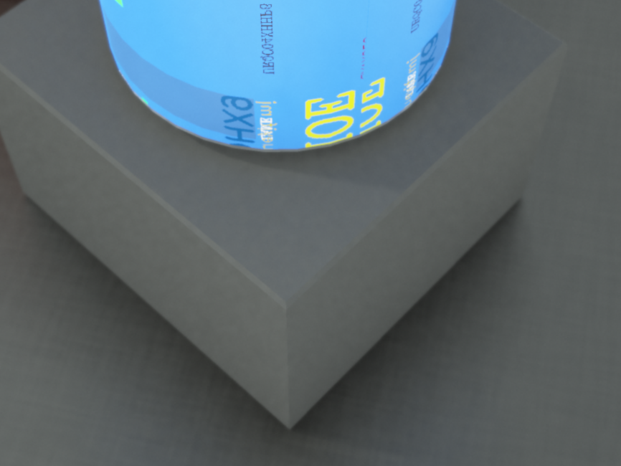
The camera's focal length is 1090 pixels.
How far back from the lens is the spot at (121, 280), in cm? 24.6
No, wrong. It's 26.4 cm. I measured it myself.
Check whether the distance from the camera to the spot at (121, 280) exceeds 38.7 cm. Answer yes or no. no
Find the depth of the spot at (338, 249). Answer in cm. 20.1
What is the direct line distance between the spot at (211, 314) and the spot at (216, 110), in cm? 5
